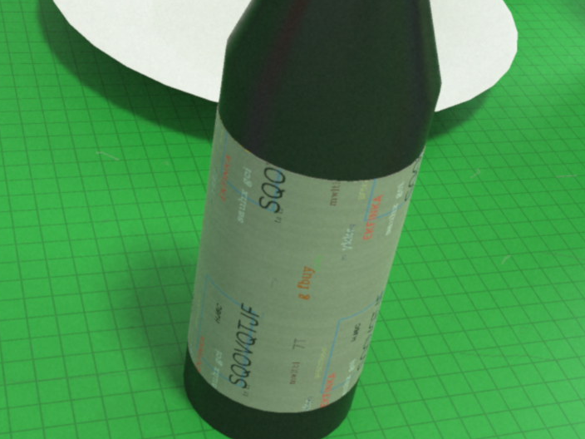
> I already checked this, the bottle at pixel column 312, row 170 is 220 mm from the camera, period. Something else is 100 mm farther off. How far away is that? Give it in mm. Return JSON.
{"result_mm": 320}
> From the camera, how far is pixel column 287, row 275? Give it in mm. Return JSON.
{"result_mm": 239}
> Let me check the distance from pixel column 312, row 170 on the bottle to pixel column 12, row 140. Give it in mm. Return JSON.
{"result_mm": 178}
